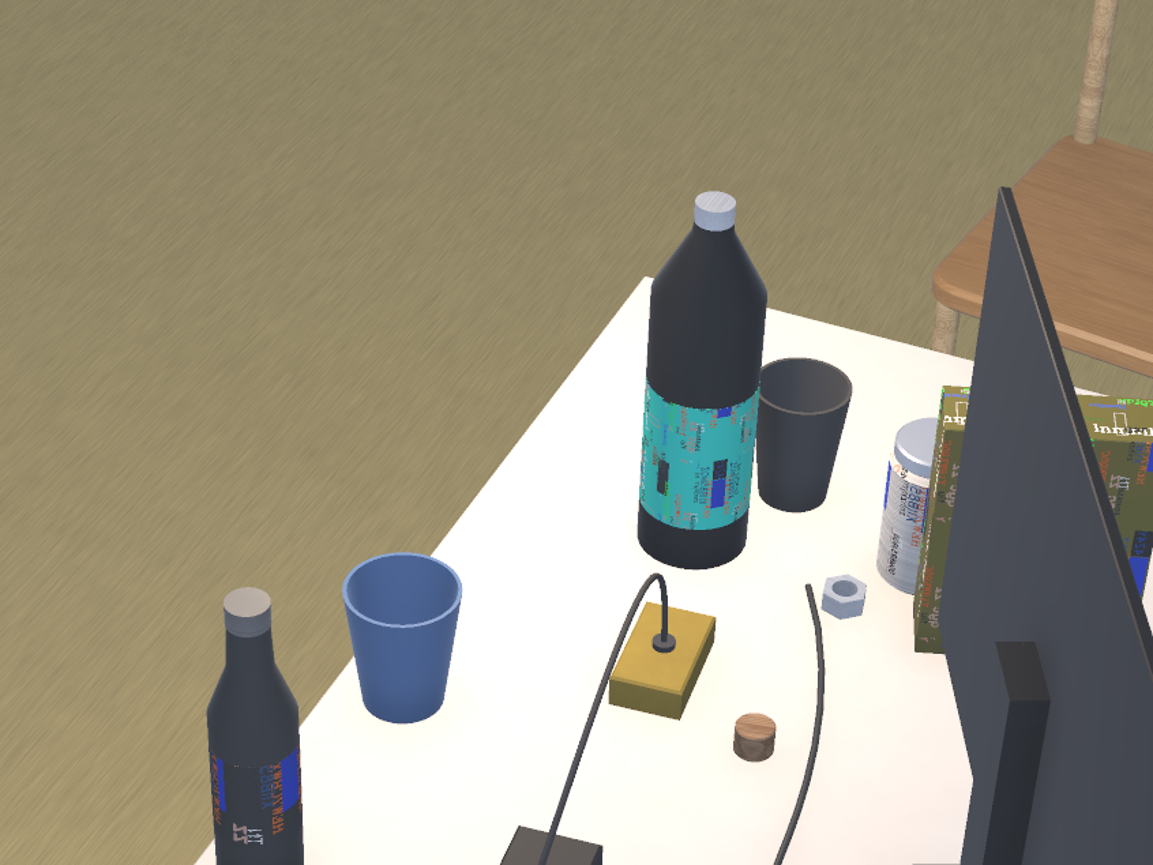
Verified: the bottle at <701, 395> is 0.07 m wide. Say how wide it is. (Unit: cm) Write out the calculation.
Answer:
Actual span = 7.0 cm (from the question)
So the width is 7.0 cm.
